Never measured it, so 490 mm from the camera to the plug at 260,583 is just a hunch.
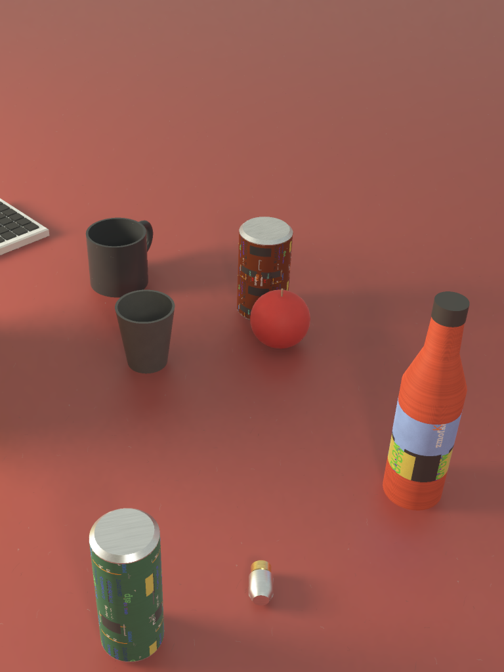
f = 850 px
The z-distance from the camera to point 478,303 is 1147 mm.
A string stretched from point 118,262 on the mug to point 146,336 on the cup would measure 173 mm.
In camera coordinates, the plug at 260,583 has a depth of 743 mm.
